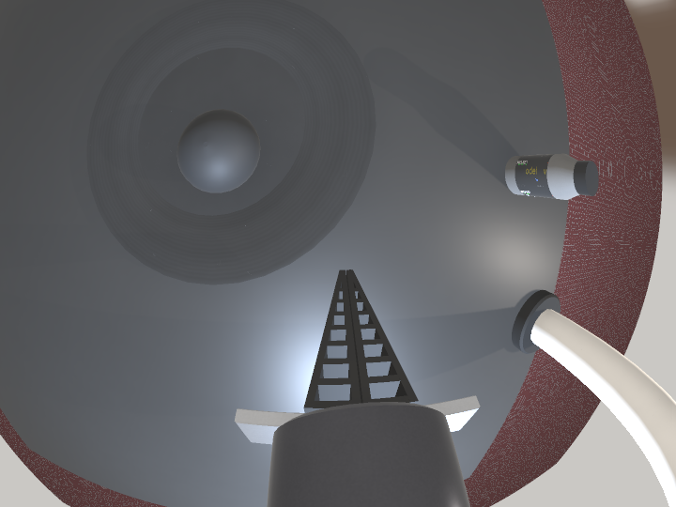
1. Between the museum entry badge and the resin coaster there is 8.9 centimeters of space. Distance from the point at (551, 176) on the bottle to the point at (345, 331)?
21.6 centimeters.
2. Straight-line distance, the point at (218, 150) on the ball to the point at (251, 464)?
37.6 centimeters.
